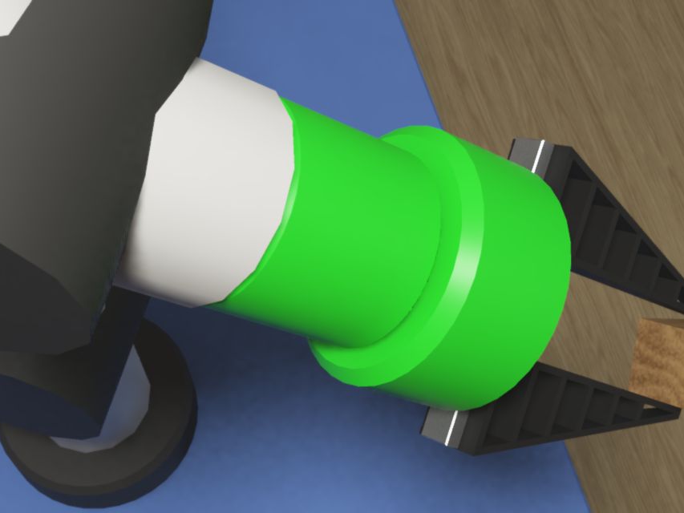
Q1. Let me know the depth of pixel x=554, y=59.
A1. It's roughly 1.752 m from the lens.

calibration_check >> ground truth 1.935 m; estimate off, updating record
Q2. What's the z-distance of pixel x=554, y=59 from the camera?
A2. The depth is 1.935 m.

